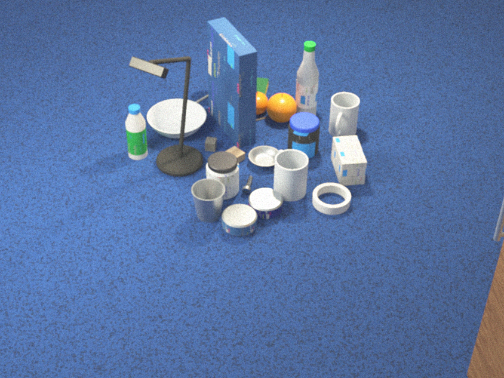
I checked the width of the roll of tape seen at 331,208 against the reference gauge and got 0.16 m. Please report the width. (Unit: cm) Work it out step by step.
Real span ≈ 16.0 cm (from the question)
No estimate is needed, so the answer is 16.0 cm.
